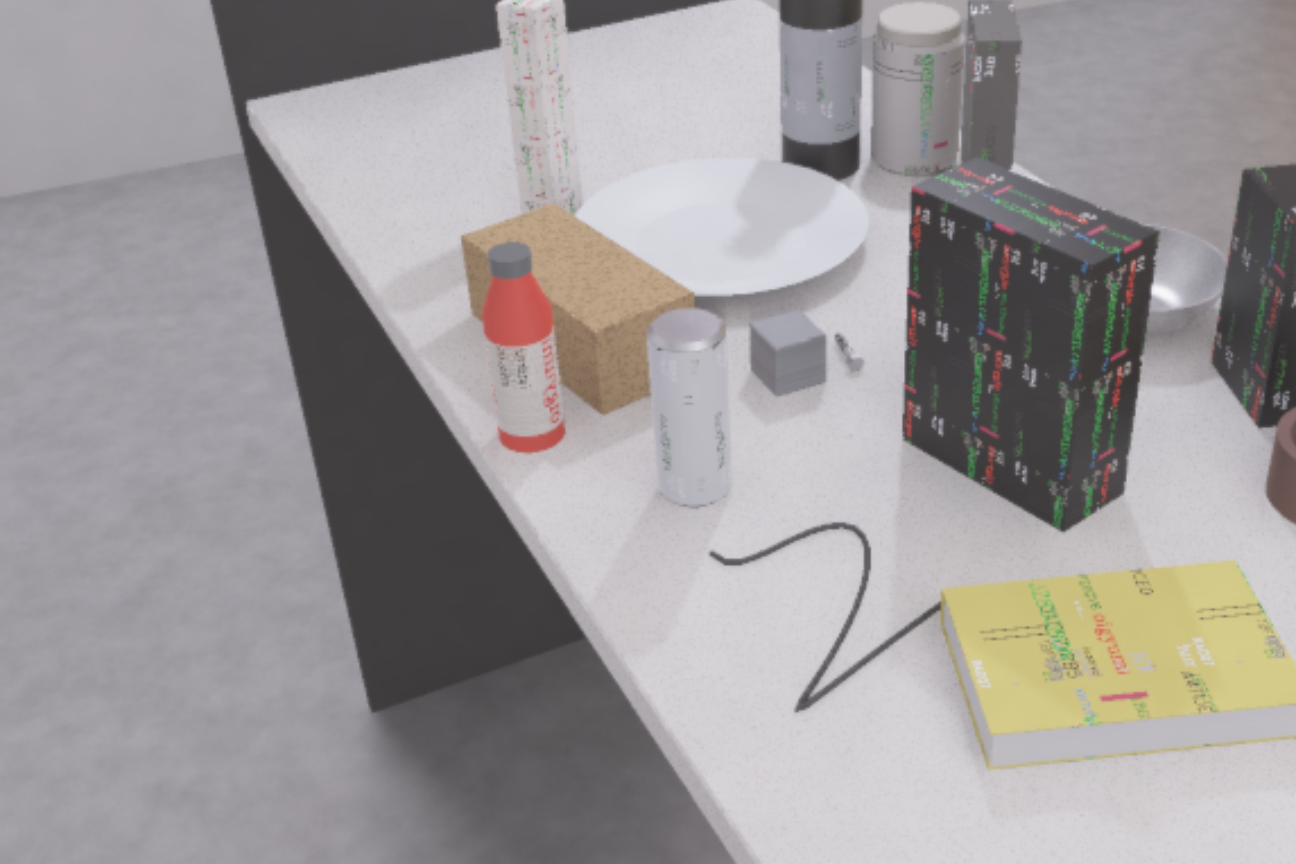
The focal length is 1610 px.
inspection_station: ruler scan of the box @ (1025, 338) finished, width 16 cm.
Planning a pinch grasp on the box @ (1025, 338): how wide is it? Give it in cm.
16 cm
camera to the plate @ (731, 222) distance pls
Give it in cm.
approx. 144.7 cm
